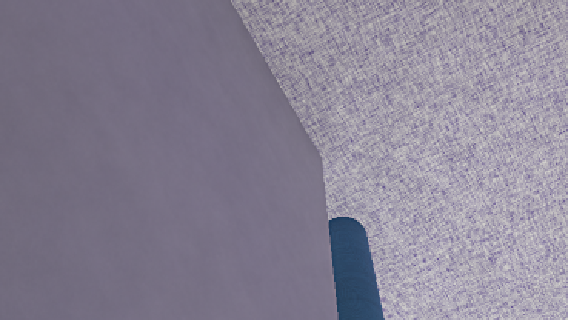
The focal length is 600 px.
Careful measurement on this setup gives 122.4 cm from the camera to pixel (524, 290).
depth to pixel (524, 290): 122.4 cm
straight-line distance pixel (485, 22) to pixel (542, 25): 9.3 cm
